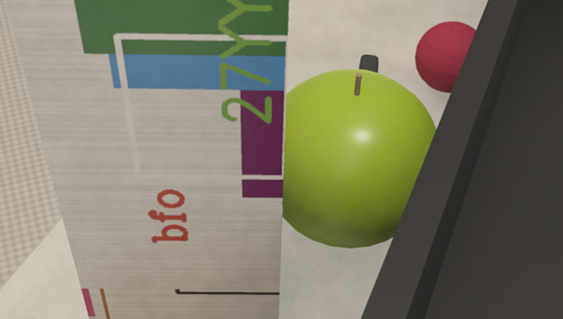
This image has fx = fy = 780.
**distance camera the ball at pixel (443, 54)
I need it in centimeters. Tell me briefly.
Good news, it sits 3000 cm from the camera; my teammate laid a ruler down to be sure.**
3000 cm can't be right. It looks like about 42.1 cm.

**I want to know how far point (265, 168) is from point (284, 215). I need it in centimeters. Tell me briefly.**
Around 12.4 cm.

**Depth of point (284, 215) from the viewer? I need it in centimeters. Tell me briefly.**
It's 34.3 cm away.

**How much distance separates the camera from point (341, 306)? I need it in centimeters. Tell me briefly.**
Roughly 34.2 cm.

